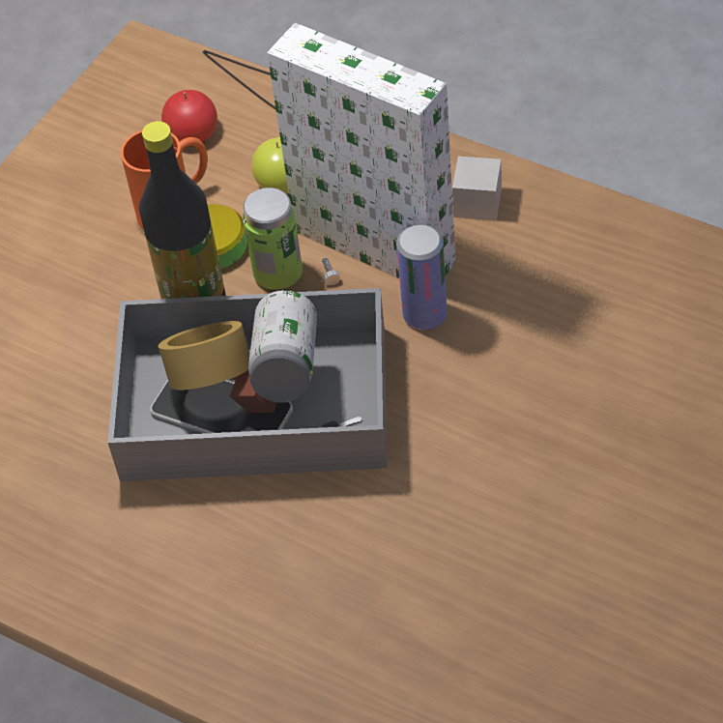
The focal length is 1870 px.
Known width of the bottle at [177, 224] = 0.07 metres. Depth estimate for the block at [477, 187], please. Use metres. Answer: Roughly 2.16 metres.
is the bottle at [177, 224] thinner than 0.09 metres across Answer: Yes.
